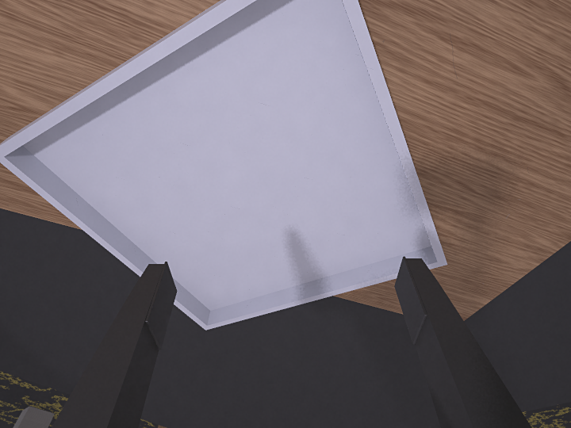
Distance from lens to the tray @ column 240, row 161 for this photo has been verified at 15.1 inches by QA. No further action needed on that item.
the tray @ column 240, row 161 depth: 15.1 inches.
